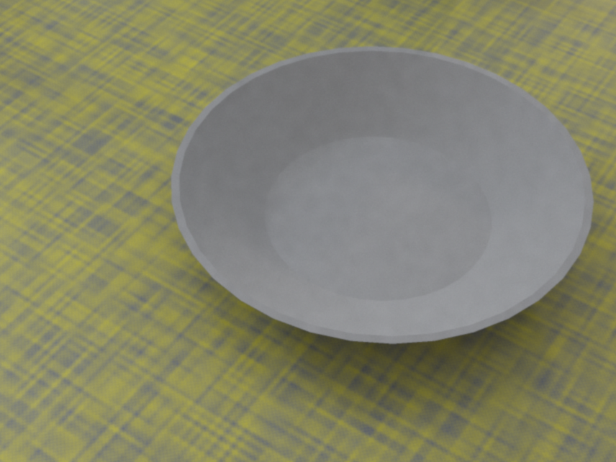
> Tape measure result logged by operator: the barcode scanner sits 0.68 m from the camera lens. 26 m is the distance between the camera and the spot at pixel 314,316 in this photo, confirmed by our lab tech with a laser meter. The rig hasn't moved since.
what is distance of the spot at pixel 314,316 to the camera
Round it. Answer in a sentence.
Roughly 0.36 m. The 26 m figure must have the wrong number or unit.
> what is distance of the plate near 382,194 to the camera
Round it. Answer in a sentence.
The depth is 0.42 m.
